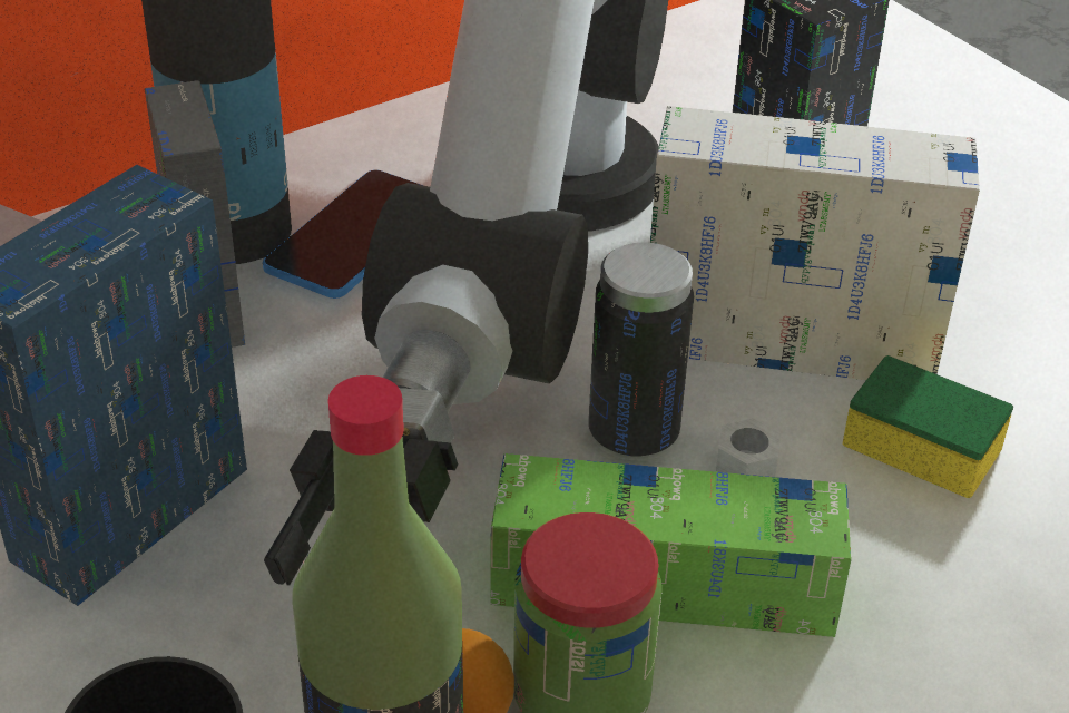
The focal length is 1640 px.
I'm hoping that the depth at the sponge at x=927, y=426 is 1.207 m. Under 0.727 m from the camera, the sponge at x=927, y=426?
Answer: No.
